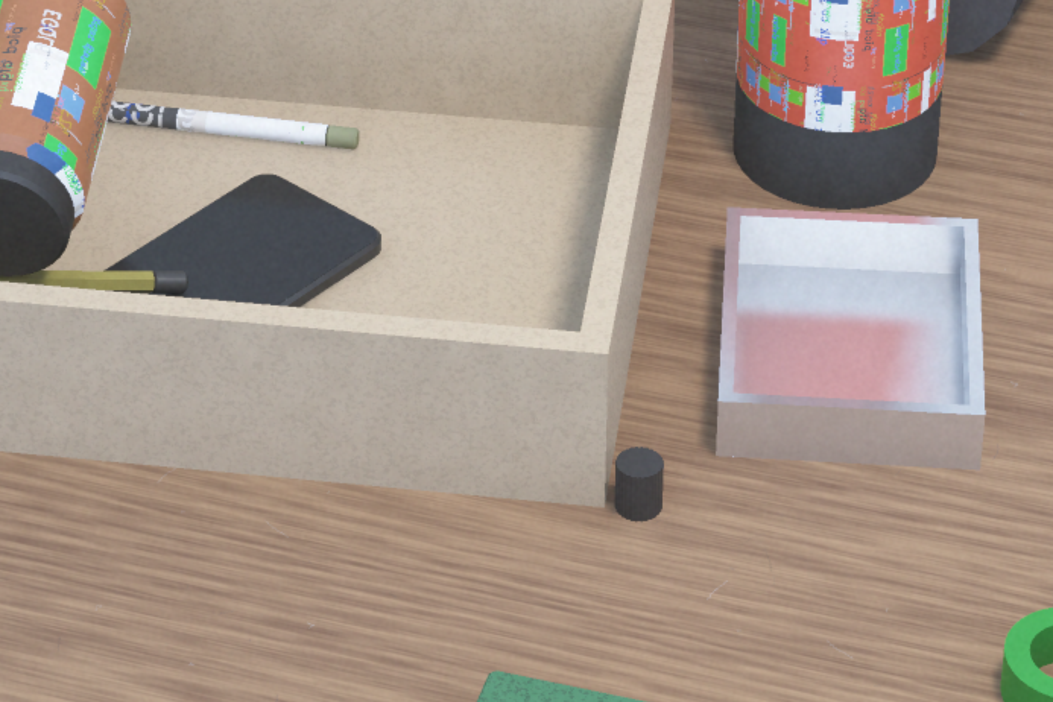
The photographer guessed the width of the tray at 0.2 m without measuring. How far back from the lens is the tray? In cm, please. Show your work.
Real size ≈ 10.2 cm
Edge pixels: (723, 332), (982, 344)
Size in the image = sqrt((982 - 723)^2 + (344 - 332)^2) = 259 px
Focal length ≈ 4080 px
Distance from the camera = focal length * real size / size in the image = 4080 * 10.2 / 259 = 160.7 cm
